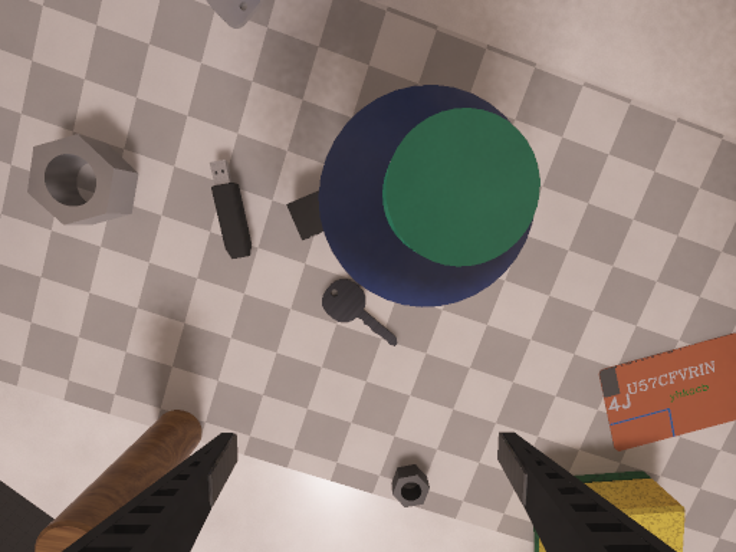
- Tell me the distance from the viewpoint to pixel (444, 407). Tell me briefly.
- Close to 221 mm.
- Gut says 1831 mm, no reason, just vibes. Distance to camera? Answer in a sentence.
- Pixel (444, 407) sits about 221 mm away.
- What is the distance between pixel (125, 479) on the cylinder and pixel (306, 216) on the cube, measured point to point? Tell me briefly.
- Roughly 141 mm in a straight line.
